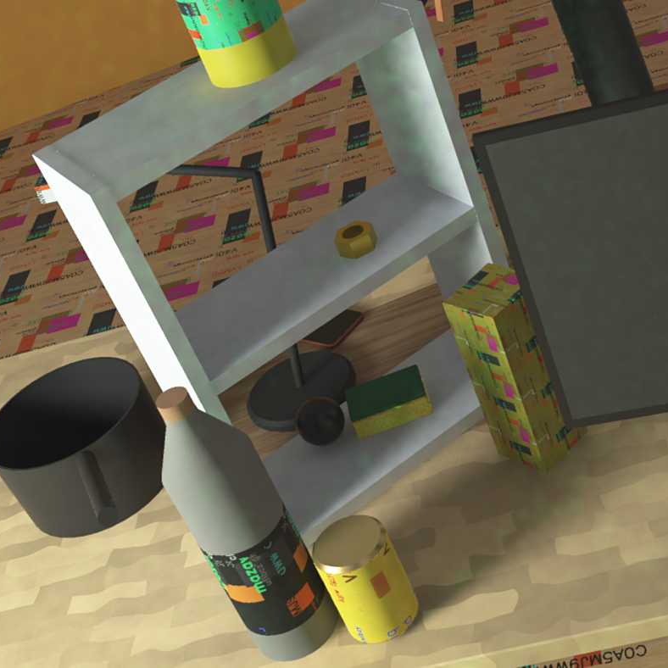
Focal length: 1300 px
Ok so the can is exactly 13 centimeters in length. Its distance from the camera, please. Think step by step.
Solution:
Real size ≈ 13.0 cm (given)
Edge pixels: (337, 520), (395, 637)
Size in pixels = √((395 − 337)² + (637 − 520)²) = 131 px
Distance = focal length × real size / size in pixels = 1300 × 13.0 / 131 = 129.0 cm
